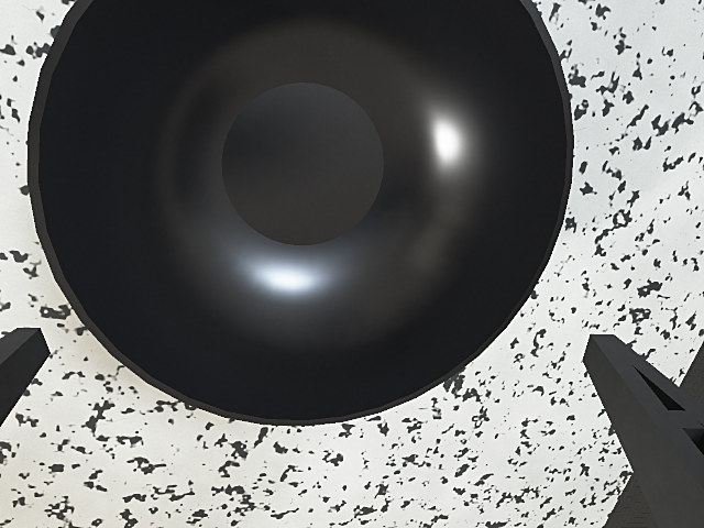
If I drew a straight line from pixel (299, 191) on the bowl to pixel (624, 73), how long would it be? 6.9 in
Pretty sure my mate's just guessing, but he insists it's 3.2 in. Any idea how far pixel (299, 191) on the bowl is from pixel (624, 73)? 6.9 in
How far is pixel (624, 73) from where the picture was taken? 10 in
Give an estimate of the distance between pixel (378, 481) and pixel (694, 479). 10.9 in
